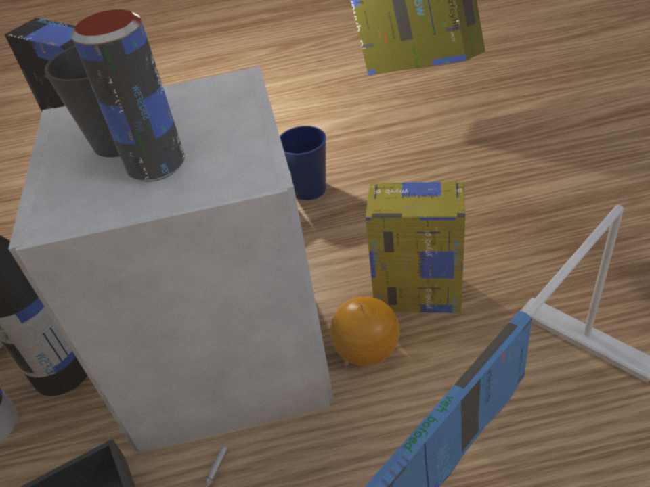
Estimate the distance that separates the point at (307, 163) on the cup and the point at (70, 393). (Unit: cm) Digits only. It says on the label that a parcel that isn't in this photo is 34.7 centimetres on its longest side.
45.3
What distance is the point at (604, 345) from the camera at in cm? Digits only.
74.4
